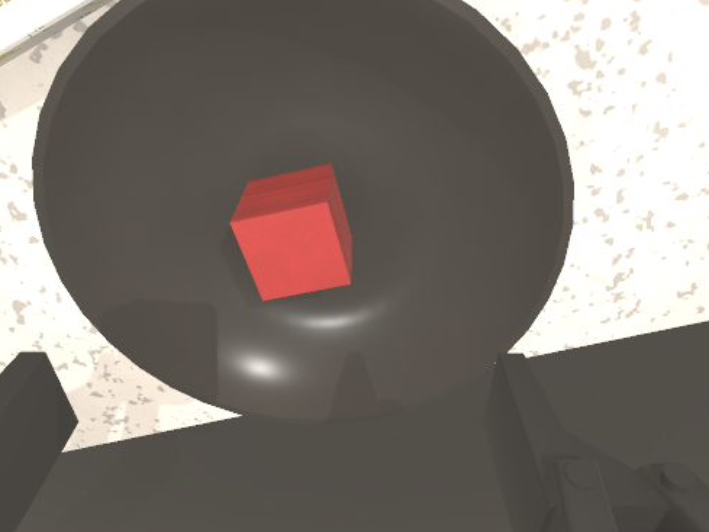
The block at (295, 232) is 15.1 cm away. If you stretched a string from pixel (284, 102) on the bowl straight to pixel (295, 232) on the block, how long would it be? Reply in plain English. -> I get 4.3 cm.
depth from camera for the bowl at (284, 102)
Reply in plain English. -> It's 15.9 cm away.
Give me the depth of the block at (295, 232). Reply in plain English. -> 15.1 cm, going by the figure you gave.
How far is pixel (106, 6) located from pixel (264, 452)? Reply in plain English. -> I get 131.6 cm.
